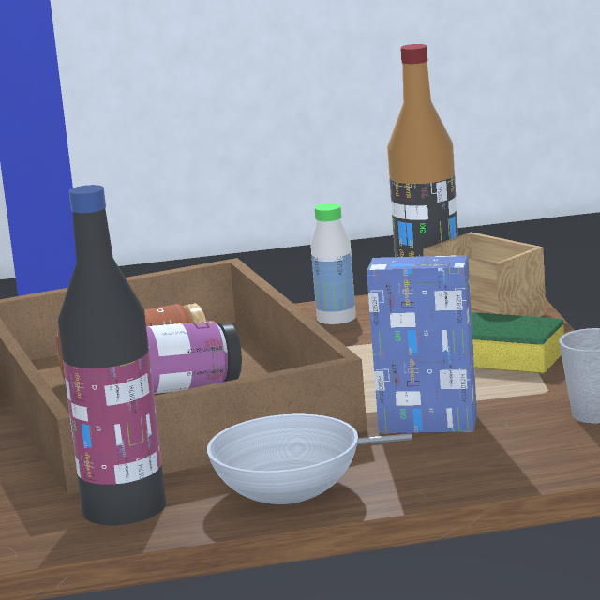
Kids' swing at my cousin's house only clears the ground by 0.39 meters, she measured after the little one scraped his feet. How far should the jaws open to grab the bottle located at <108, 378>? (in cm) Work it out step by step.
Distance from the camera ≈ 173.3 cm
Endpoints: (63, 359), (148, 349)
Span in the image = √((148 - 63)² + (359 - 349)²) = 86 px
Focal length ≈ 1970 px
Physical span = distance from the camera · span in the image / focal length = 173.3 · 86 / 1970 = 7.6 cm
